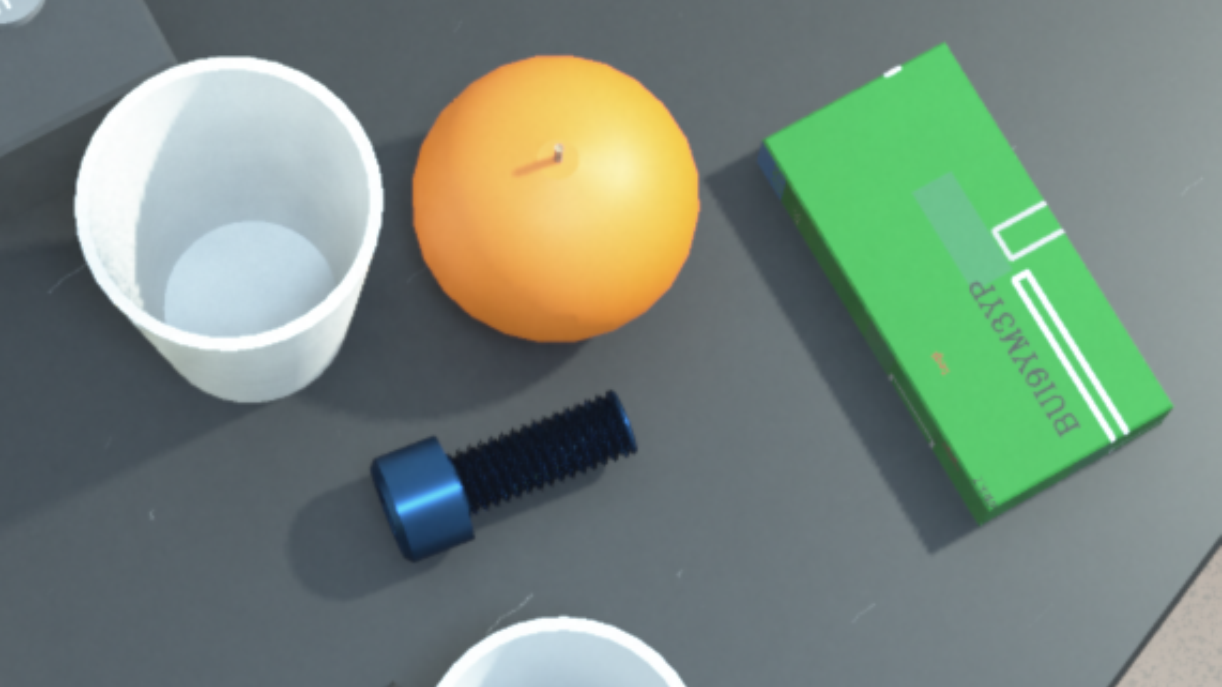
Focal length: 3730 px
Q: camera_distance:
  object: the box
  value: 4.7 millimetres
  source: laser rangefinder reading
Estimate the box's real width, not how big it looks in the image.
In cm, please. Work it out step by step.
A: 4.7 millimetres can't be right, so I'll go by the picture.
Depth ≈ 104.6 cm
Opposite edges: (867, 339), (1057, 223)
Apparent size = √((1057 - 867)² + (339 - 223)²) = 223 px
True size = depth × apparent size / focal length = 104.6 × 223 / 3730 = 6.3 cm
